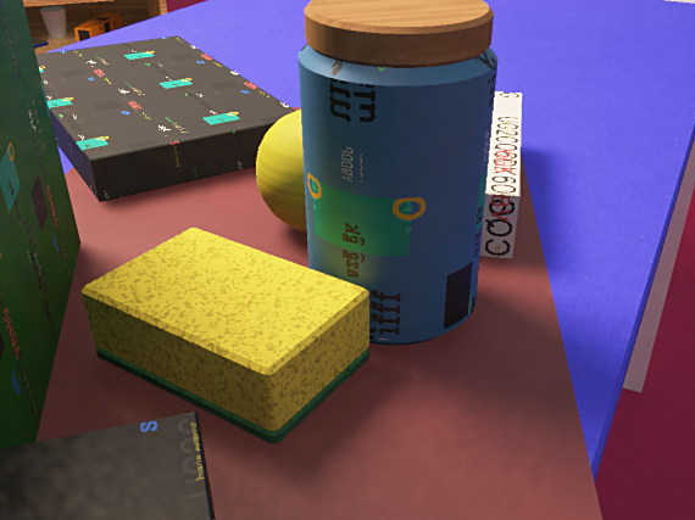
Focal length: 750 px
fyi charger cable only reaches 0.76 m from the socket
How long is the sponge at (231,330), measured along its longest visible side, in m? 0.112 m.
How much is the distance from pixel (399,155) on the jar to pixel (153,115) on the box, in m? 0.292 m.
